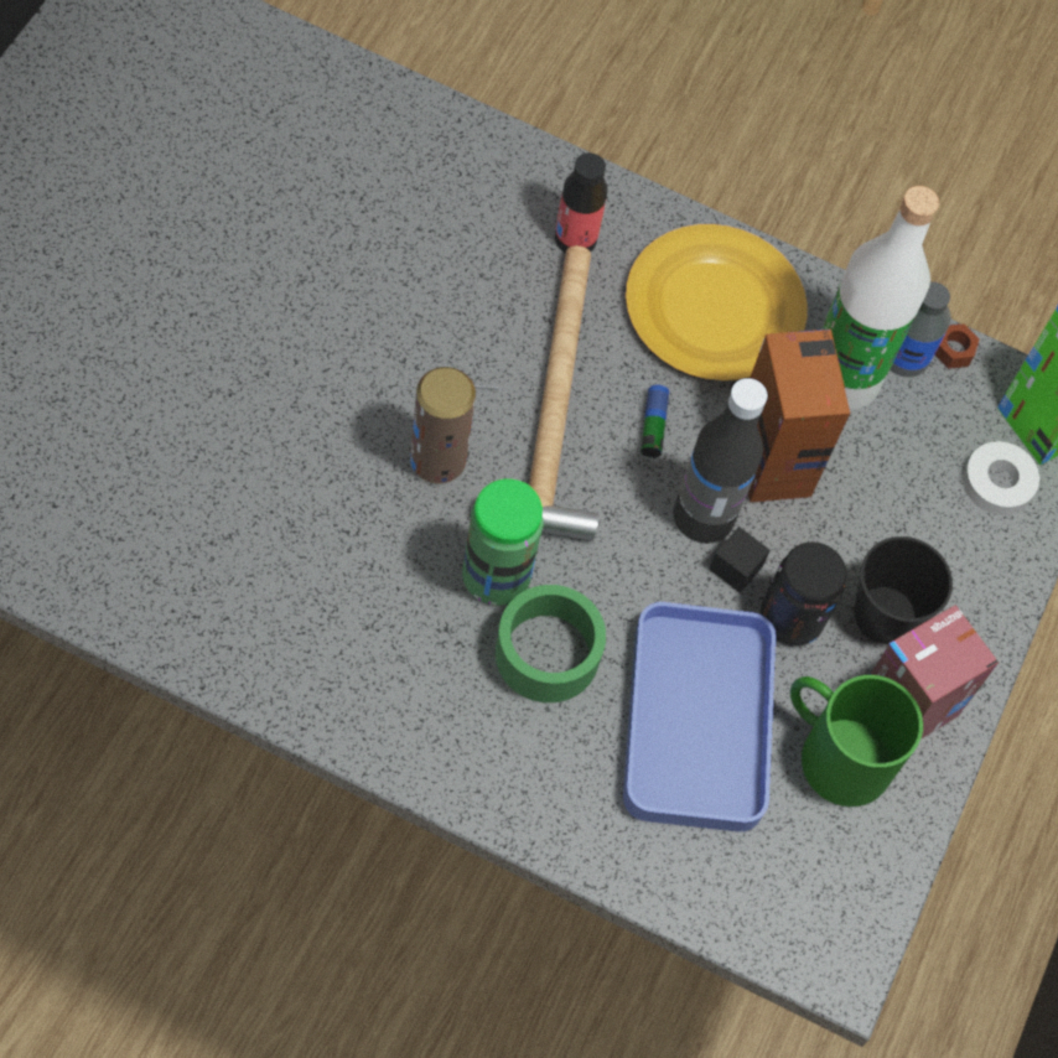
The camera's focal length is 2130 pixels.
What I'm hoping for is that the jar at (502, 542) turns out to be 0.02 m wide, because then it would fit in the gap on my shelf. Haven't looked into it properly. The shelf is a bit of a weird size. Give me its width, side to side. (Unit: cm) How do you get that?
Depth ≈ 184.6 cm
Edge pixels: (467, 535), (537, 547)
Span in the image = √((537 − 467)² + (547 − 535)²) = 71 px
Real span = depth × span in the image / focal length = 184.6 × 71 / 2130 = 6.2 cm
